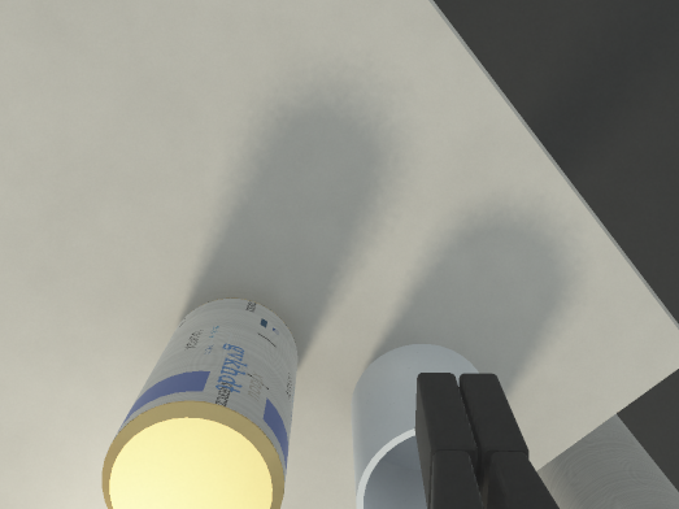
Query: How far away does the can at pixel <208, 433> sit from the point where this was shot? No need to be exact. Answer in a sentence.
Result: The depth is 0.26 metres.
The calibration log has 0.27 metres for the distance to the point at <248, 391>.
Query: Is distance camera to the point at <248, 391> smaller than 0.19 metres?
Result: No
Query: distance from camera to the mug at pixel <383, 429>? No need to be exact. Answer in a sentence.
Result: The camera is 0.3 metres from the mug at pixel <383, 429>.
